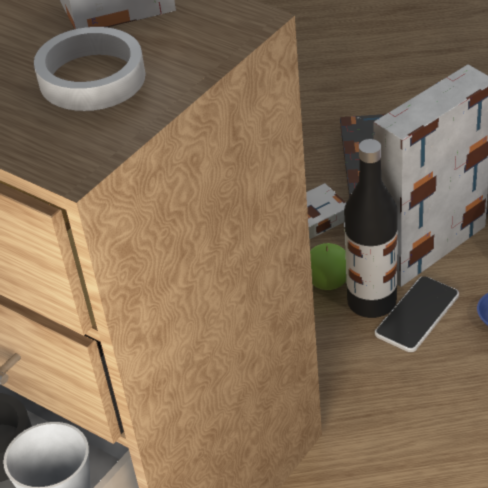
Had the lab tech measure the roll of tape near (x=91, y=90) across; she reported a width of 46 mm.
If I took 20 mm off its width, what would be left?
26 mm.
